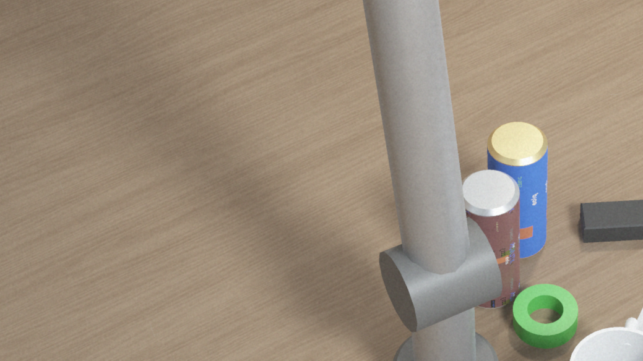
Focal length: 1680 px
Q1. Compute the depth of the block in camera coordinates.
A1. Approx. 1.54 meters.

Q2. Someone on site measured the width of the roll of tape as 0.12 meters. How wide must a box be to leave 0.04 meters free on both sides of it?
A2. 0.2 meters.

